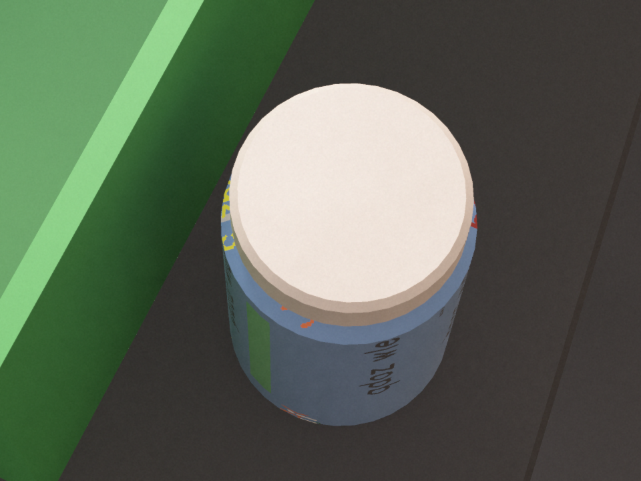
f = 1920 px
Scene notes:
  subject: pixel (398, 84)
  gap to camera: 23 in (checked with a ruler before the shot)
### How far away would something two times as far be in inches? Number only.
46

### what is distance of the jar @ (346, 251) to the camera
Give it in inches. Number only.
17.7

